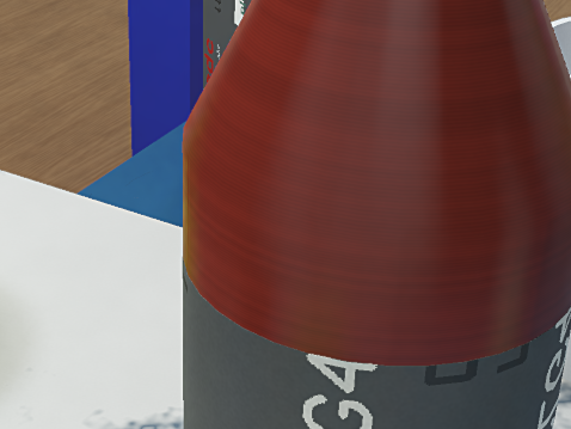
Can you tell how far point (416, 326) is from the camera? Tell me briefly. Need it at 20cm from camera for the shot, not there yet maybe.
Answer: Roughly 16.6cm.
